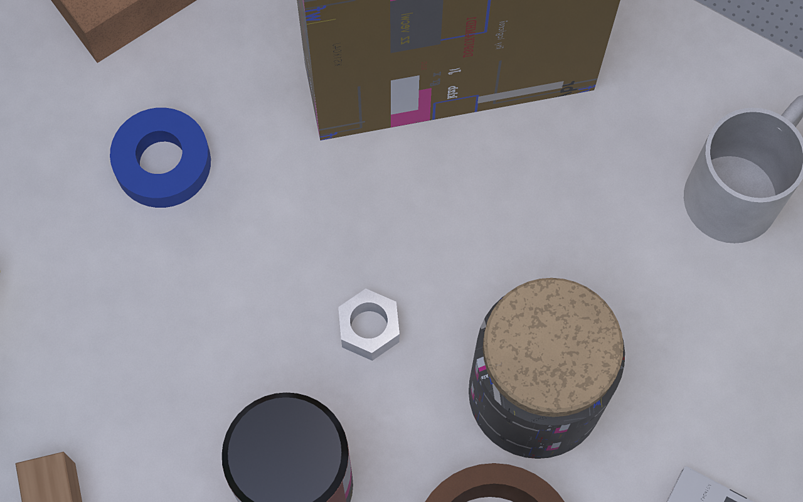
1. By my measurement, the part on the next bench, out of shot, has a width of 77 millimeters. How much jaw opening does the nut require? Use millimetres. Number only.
38
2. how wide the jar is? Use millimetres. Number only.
87
